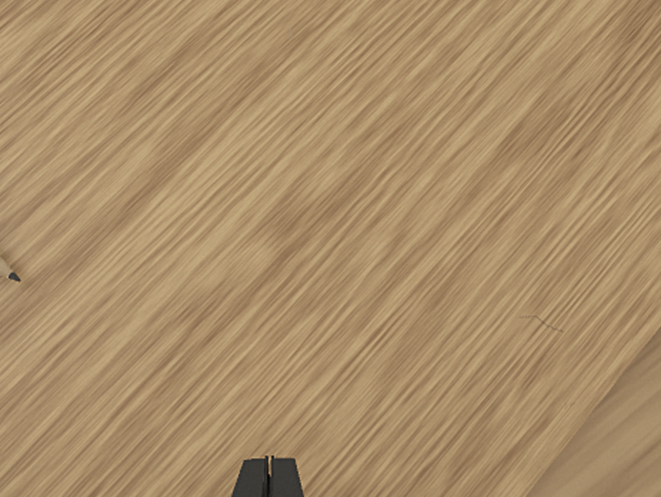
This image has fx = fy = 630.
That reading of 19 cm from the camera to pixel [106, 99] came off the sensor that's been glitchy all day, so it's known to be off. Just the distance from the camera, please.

Approx. 20 cm.

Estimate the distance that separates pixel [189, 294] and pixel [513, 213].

Approx. 10 cm.

